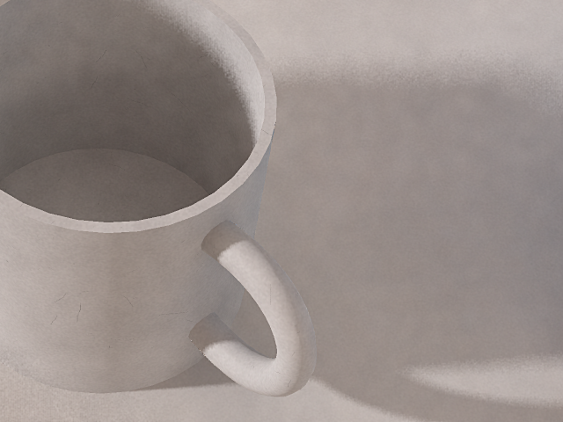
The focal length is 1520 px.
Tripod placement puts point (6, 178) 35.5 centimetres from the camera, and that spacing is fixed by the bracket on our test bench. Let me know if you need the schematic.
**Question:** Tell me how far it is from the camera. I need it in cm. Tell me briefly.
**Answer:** The camera is separated from point (6, 178) by 35.5 centimetres.

